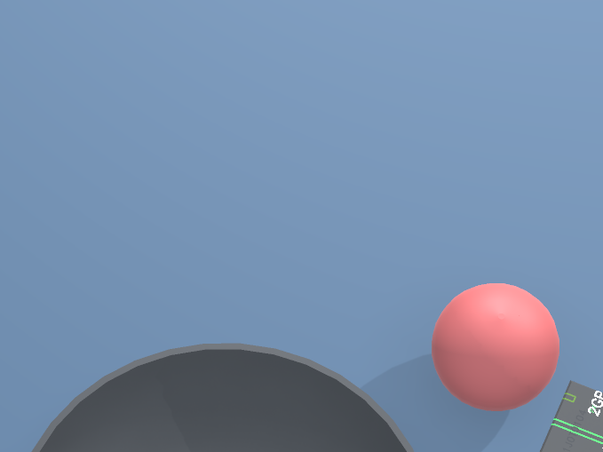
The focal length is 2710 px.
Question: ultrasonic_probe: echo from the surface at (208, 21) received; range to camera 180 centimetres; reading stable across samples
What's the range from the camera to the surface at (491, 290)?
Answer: 162 centimetres

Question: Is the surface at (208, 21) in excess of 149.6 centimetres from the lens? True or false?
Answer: true

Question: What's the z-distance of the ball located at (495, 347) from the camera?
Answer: 159.8 centimetres

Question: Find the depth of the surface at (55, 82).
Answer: 177.2 centimetres

